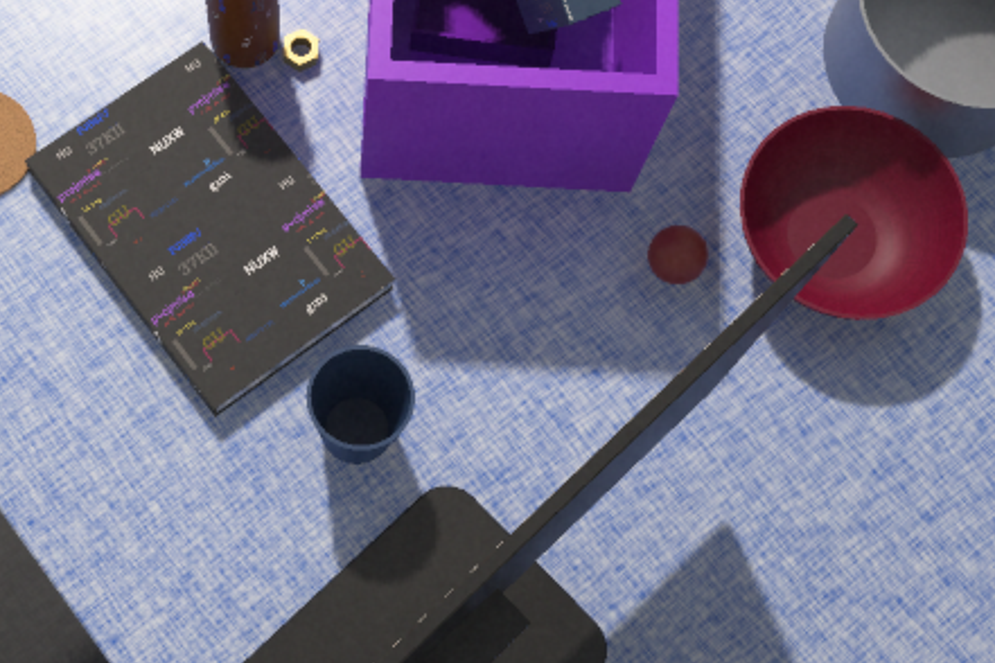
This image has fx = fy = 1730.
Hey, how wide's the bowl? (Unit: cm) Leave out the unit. 15.5
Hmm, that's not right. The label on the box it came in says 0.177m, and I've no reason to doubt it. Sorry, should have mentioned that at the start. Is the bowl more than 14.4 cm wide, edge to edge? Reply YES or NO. YES
